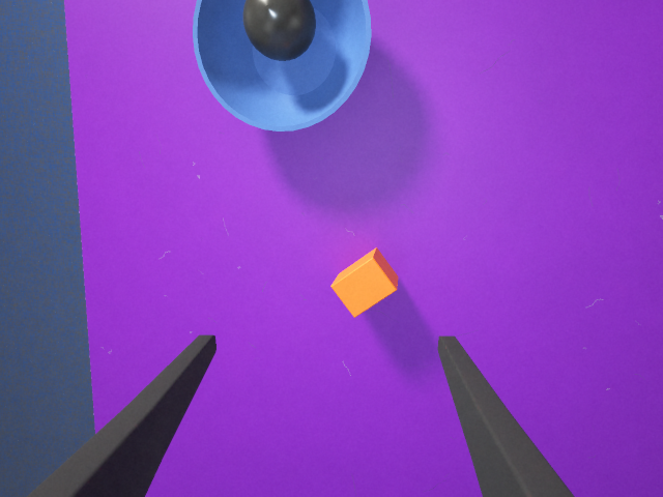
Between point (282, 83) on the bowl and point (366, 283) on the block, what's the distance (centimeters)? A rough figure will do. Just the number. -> 15
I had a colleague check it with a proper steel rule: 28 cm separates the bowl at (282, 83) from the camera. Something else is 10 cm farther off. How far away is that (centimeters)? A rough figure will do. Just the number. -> 38
